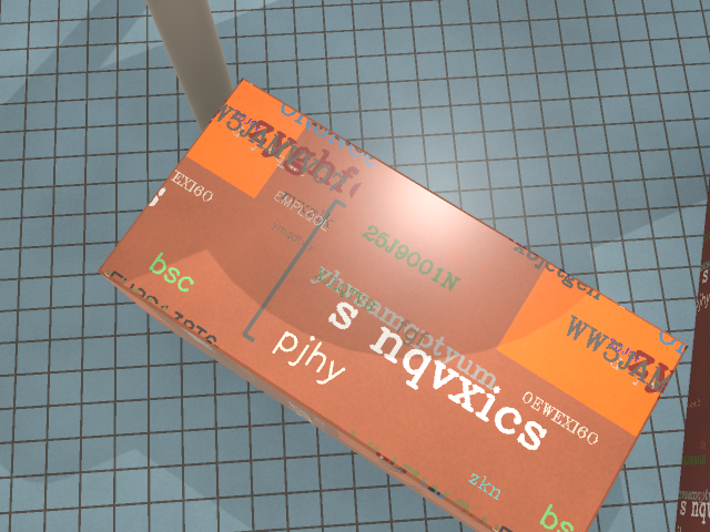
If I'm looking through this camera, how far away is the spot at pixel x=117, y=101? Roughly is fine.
about 12 inches
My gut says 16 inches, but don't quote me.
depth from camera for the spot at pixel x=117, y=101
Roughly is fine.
about 12 inches
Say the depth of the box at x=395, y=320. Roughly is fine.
about 8 inches
